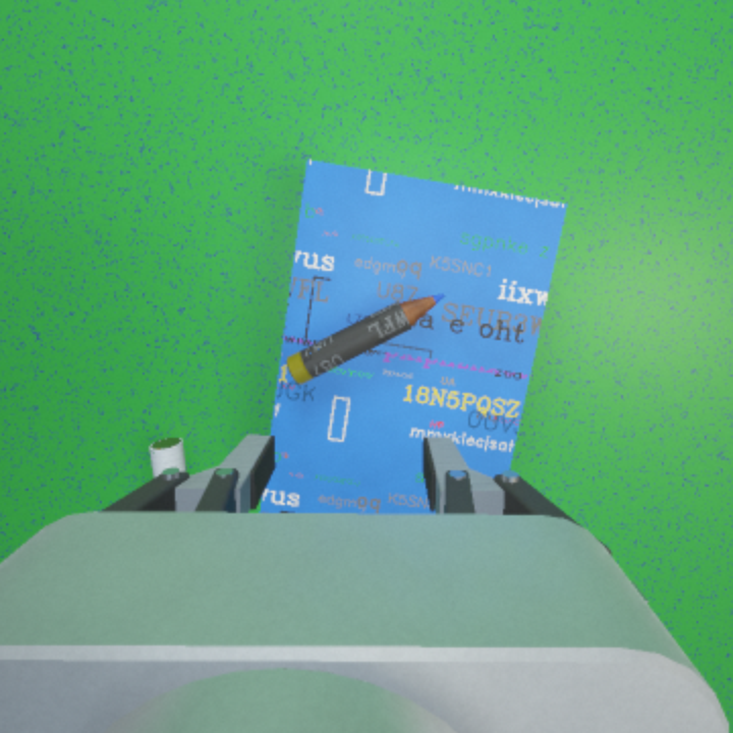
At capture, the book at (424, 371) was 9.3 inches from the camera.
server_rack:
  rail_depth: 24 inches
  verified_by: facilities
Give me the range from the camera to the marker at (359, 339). Around 8.6 inches
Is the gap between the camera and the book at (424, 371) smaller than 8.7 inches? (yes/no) No
